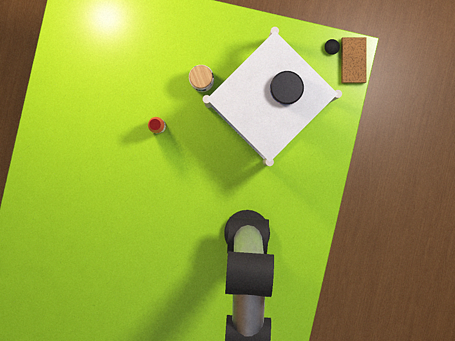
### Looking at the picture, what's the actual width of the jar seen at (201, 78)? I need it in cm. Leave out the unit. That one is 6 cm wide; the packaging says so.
6

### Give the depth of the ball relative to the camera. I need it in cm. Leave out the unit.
252

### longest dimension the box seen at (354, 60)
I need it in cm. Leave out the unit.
12

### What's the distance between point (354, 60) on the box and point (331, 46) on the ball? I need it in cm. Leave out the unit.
7

